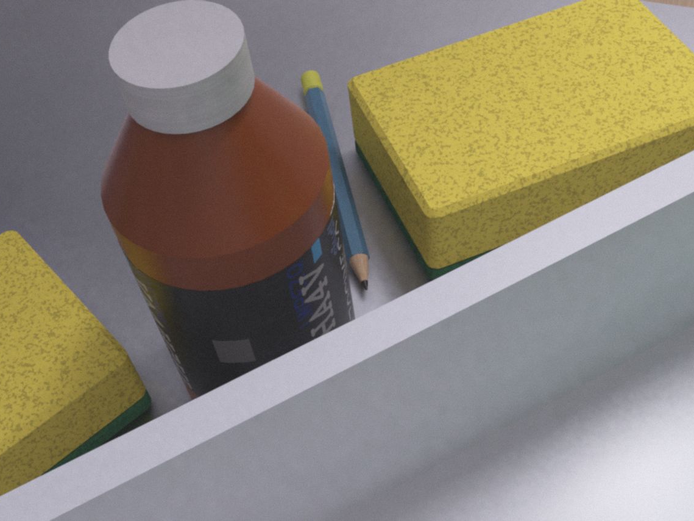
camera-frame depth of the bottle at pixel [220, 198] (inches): 8.1
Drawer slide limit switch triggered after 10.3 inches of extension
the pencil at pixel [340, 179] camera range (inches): 13.2
